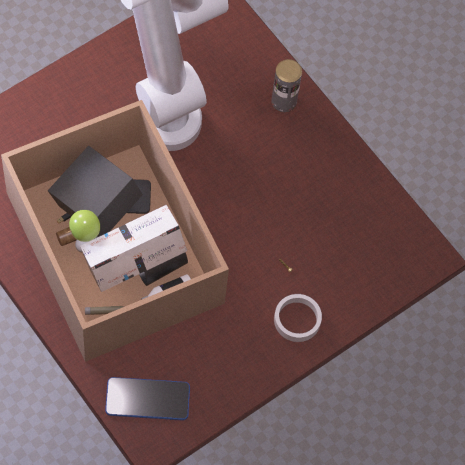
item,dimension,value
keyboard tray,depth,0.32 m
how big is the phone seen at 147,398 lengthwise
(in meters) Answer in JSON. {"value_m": 0.16}
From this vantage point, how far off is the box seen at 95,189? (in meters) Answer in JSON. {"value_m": 3.46}
